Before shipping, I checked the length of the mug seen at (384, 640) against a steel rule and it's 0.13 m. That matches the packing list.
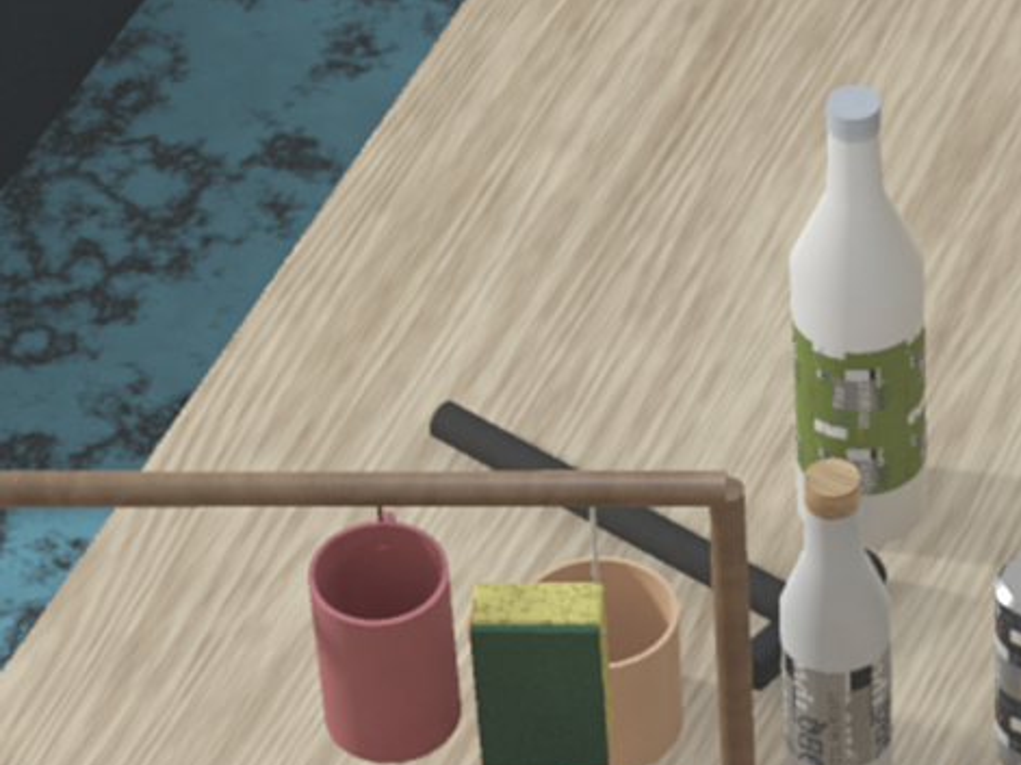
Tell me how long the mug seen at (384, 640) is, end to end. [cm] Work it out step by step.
Physical size = 13.0 cm (given)
So the length is 13.0 cm.
